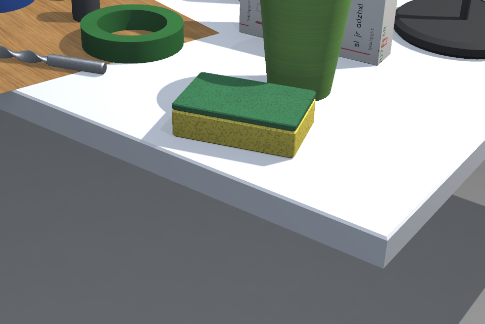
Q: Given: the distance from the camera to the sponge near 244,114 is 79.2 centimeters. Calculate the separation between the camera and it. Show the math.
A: Depth ≈ 79.2 cm, as given
Answer: 79.2 cm
